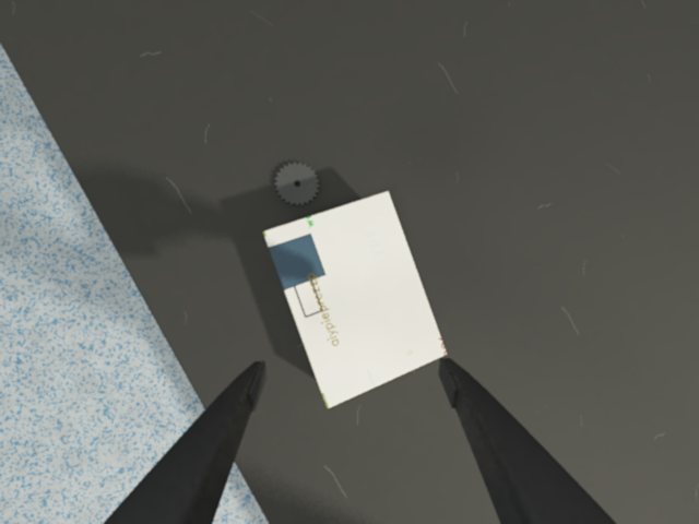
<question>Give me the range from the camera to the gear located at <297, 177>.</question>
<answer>Somewhere near 0.288 m.</answer>
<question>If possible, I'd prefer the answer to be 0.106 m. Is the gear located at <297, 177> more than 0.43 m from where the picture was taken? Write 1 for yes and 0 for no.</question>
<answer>0</answer>
